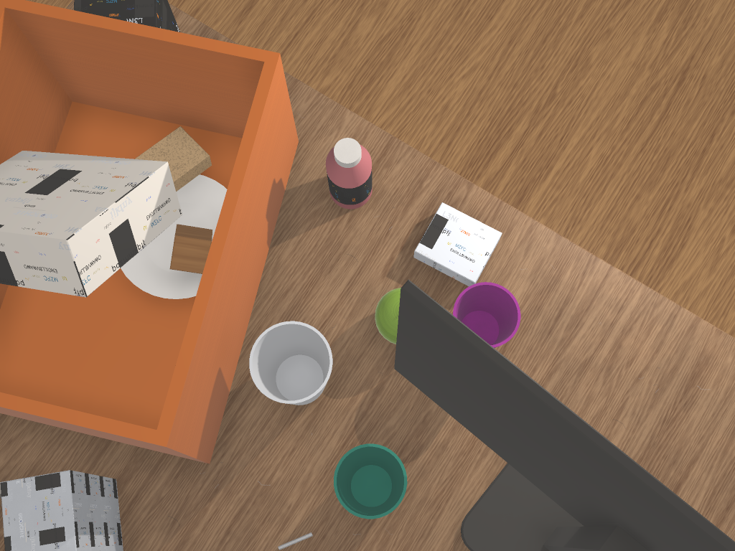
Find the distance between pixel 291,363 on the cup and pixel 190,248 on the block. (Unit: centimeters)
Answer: 17.3 centimetres.
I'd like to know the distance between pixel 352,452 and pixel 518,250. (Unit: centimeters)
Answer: 33 centimetres.
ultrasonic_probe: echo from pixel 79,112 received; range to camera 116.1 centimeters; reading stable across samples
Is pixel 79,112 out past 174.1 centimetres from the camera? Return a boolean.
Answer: False
